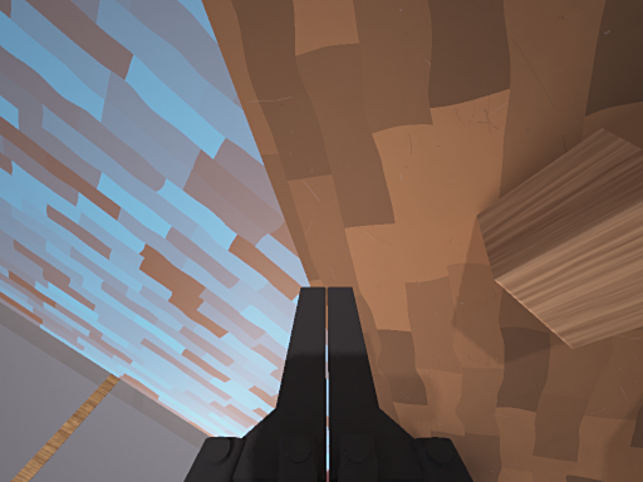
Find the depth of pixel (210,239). ~203 mm.
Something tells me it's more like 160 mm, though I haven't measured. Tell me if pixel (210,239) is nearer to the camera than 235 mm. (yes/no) Yes.
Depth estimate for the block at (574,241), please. ~88 mm.
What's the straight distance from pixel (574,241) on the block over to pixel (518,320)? ~98 mm.
